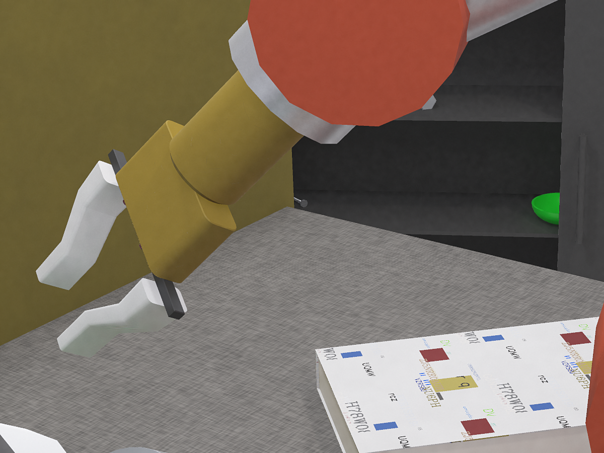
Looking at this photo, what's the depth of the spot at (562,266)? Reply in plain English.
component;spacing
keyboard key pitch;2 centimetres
Somewhere near 206 centimetres.
